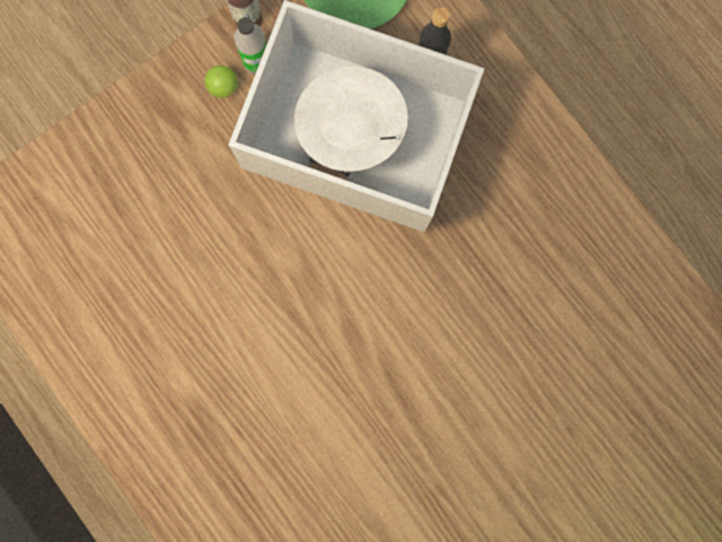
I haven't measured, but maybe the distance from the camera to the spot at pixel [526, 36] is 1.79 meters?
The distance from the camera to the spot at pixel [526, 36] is 2.47 meters.
